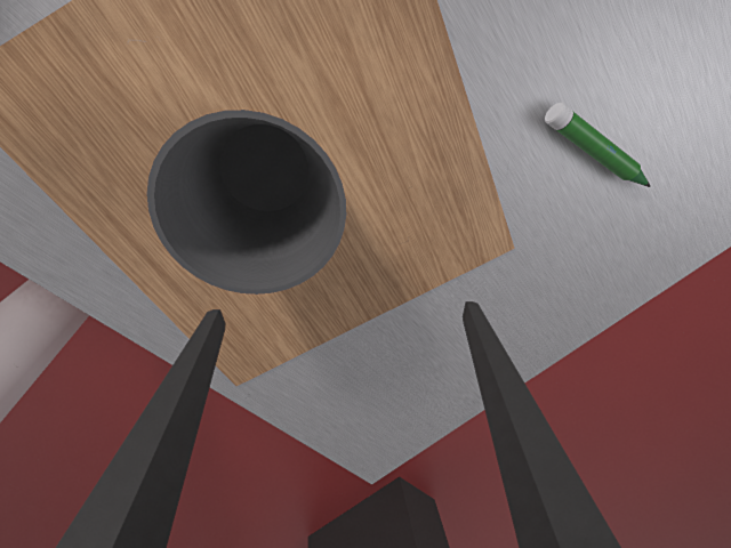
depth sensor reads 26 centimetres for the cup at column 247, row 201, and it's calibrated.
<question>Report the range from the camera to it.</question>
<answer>26 centimetres.</answer>
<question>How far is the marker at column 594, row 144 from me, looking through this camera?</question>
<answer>27 centimetres.</answer>
